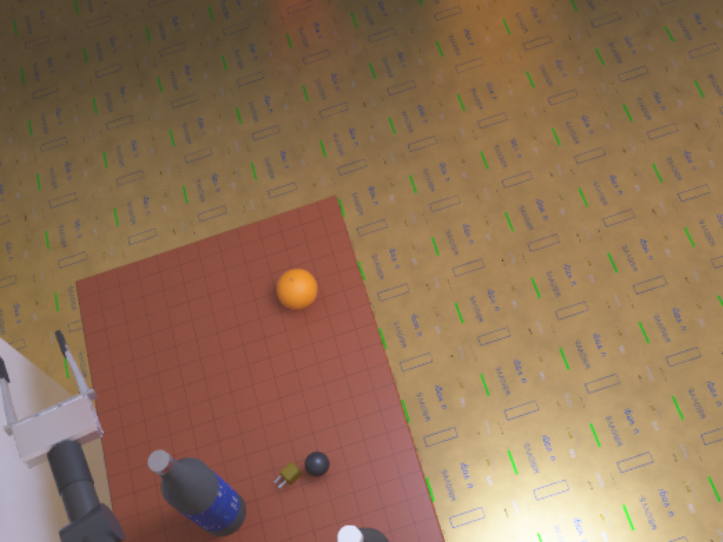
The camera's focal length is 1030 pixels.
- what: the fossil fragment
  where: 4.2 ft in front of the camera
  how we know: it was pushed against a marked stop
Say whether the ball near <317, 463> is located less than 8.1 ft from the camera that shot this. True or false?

True

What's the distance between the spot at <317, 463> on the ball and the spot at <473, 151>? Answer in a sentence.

Going straight from the spot at <317, 463> on the ball to the spot at <473, 151> covers 4.1 ft.

